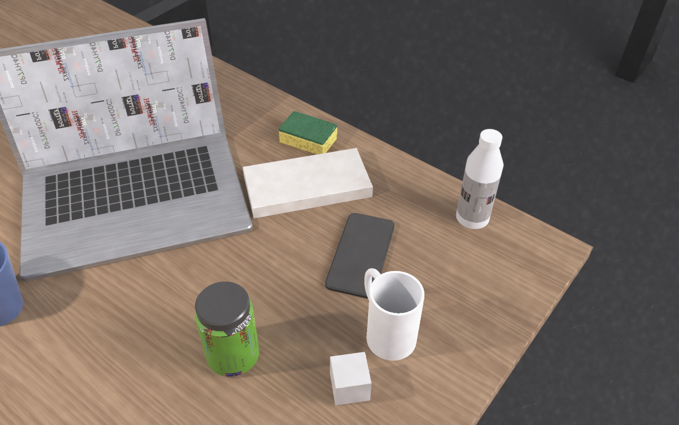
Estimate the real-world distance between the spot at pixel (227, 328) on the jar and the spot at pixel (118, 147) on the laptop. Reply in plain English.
That's roughly 47.8 centimetres.
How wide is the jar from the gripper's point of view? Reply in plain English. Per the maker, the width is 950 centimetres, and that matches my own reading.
About 6.5 centimetres, going by the photo. Is 950 centimetres a typo?
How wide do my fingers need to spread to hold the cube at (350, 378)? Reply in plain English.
Probably around 4.6 centimetres.
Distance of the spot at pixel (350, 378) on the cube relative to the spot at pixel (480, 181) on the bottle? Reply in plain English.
Somewhere around 34.4 centimetres.
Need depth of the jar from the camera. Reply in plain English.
Maybe 74.5 centimetres.
